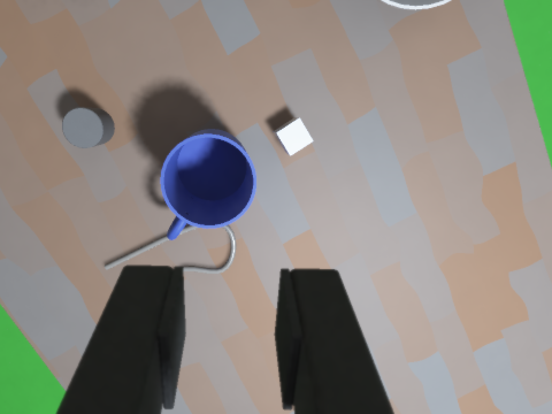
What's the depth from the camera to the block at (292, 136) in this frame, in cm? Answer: Around 42.3 cm
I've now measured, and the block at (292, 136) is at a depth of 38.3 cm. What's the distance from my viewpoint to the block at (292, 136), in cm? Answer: 38.3 cm
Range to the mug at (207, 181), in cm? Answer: Around 40.5 cm
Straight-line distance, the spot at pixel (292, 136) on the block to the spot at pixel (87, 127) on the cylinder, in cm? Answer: Around 19.3 cm
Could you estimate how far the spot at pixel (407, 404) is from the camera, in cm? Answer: Around 51.3 cm
